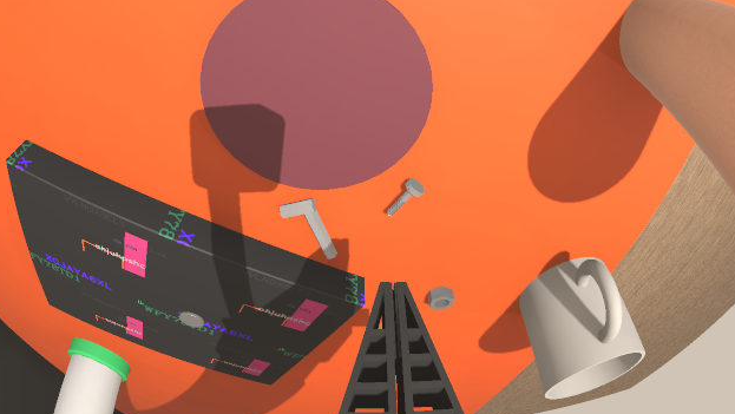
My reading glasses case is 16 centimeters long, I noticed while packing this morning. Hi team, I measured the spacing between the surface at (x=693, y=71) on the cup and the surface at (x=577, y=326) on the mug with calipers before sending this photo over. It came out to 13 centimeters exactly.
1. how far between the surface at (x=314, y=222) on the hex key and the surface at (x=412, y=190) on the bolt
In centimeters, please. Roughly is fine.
It comes to 4 centimeters.
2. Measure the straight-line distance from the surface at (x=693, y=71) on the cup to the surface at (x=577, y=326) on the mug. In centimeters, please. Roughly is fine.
You said it's 13 centimeters.
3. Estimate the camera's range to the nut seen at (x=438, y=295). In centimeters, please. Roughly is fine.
The depth is 18 centimeters.
